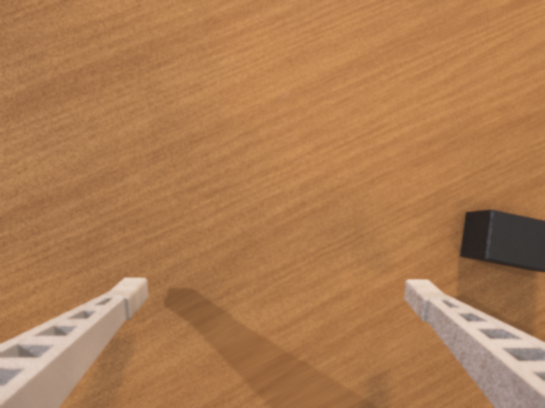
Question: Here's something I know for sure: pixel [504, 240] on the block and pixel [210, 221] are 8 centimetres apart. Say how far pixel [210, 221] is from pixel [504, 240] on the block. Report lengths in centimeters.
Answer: 8 centimetres

